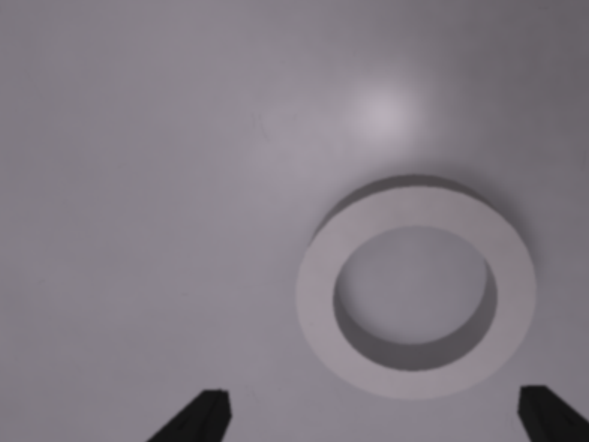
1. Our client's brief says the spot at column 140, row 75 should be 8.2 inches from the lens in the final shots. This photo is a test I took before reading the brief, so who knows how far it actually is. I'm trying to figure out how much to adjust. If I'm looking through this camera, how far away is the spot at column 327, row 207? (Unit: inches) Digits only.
8.6
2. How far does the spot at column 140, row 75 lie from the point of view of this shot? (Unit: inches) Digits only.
8.5
